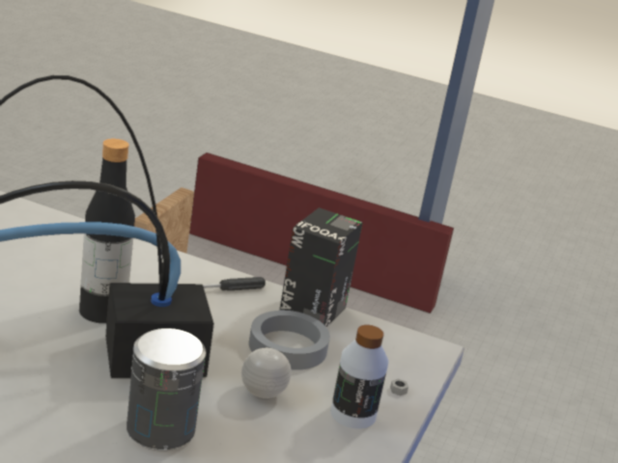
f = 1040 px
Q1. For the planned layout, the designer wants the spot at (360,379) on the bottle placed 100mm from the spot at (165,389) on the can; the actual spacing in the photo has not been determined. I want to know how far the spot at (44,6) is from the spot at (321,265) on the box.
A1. They're about 4946mm apart.

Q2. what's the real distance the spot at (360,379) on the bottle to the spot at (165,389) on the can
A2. That's roughly 225mm.

